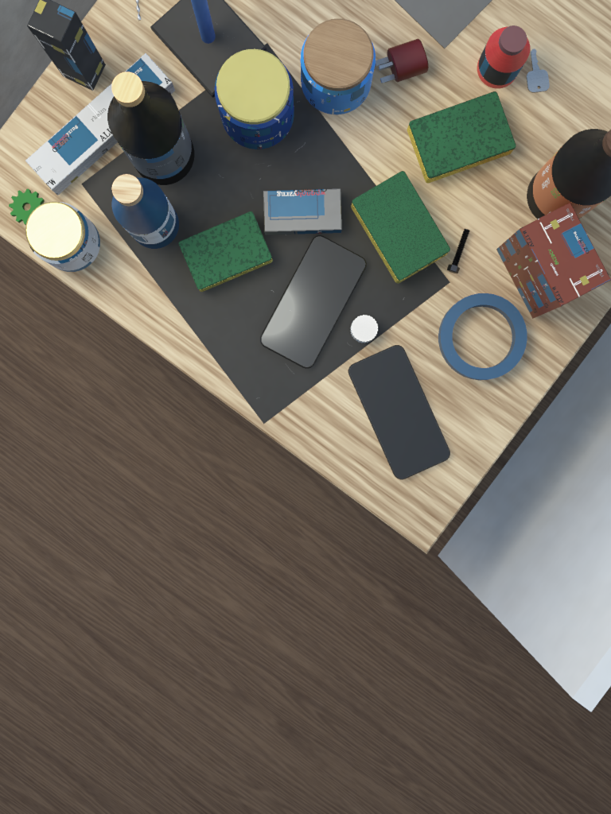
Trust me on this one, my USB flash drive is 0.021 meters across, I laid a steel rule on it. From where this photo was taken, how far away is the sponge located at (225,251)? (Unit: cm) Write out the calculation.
Physical size ≈ 6.5 cm
Edges: (215, 227), (236, 276)
Apparent size = √((236 - 215)² + (276 - 227)²) = 53 px
Focal length ≈ 1210 px
Distance = focal length × physical size / apparent size = 1210 × 6.5 / 53 = 148.4 cm
